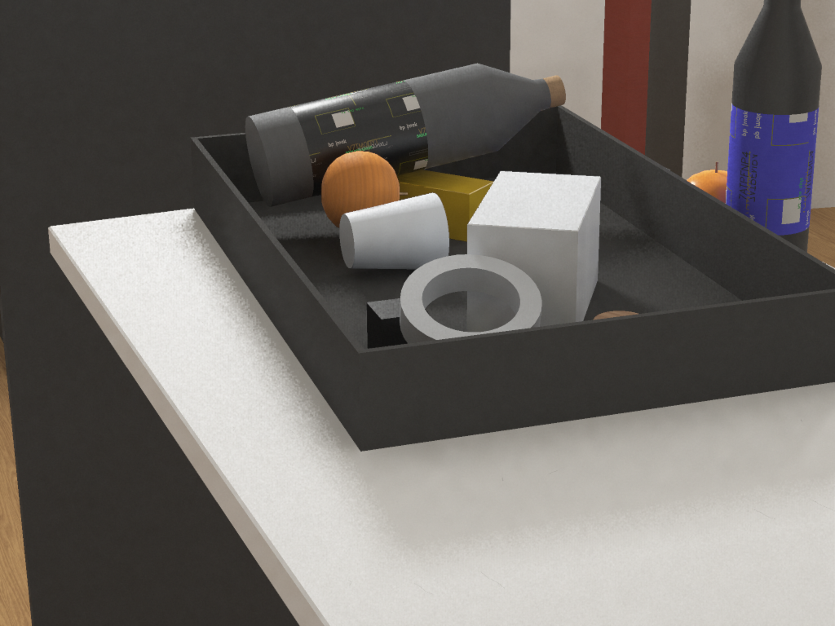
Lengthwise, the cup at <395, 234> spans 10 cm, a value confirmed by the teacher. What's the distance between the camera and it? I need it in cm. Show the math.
Physical size = 10.0 cm (as stated)
Opposite edges: (342, 250), (446, 225)
Apparent size = sqrt((446 - 342)^2 + (250 - 225)^2) = 107 px
Focal length ≈ 1710 px
Distance = focal length * physical size / apparent size = 1710 * 10.0 / 107 = 159.8 cm
